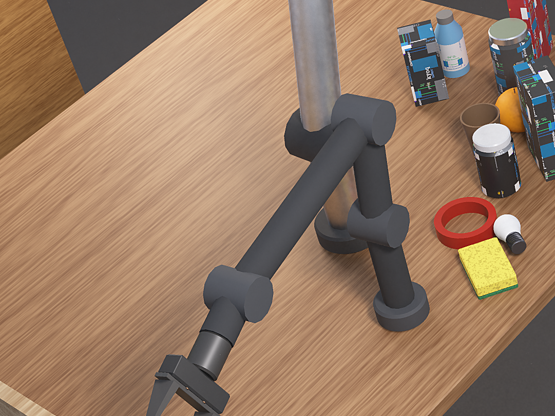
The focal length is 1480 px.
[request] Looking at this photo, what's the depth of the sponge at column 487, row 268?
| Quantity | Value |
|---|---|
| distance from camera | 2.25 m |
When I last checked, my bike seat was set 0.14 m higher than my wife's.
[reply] Based on your figure, 2.25 m.
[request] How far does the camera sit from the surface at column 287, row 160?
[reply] The camera is 2.63 m from the surface at column 287, row 160.
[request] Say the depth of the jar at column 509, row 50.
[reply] 2.5 m from the camera.
